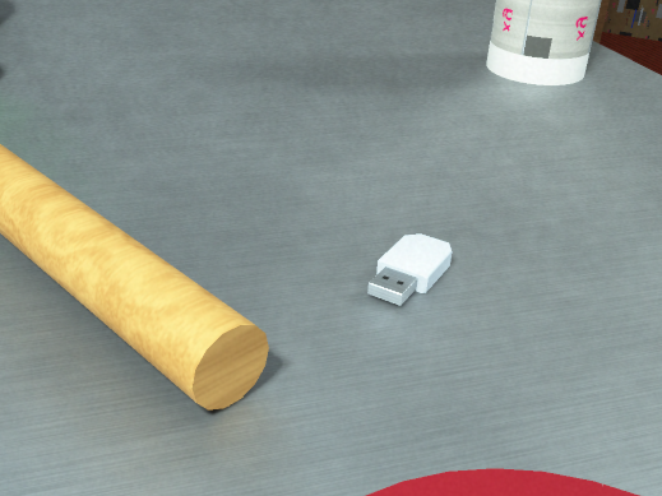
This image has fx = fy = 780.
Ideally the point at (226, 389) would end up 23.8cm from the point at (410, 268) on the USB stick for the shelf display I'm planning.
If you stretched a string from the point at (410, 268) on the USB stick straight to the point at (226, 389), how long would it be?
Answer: 8.2cm
